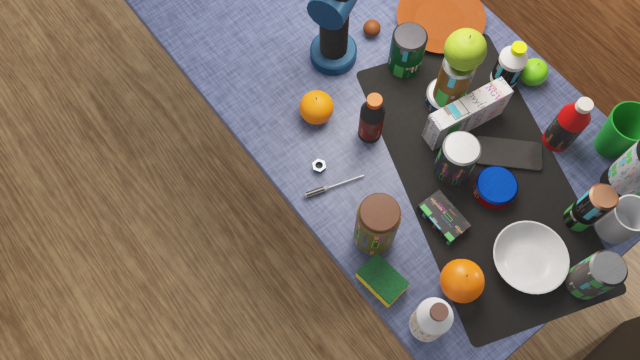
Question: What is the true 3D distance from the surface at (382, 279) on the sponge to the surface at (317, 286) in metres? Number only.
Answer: 0.714

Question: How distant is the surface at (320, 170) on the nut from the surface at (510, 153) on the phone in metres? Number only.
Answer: 0.4

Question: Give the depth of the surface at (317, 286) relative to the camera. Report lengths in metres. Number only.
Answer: 1.798

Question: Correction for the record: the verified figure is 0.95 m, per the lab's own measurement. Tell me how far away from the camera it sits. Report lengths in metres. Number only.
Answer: 0.95

